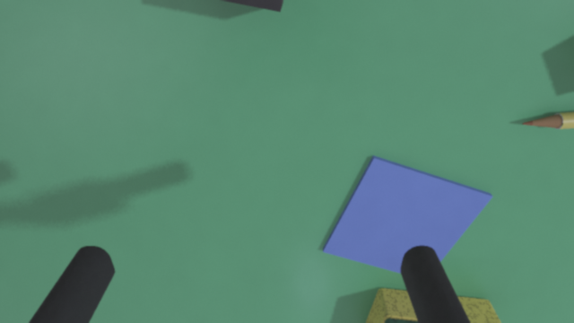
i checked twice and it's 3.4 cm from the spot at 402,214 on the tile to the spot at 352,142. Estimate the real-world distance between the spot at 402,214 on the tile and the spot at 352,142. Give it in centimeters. 3.4
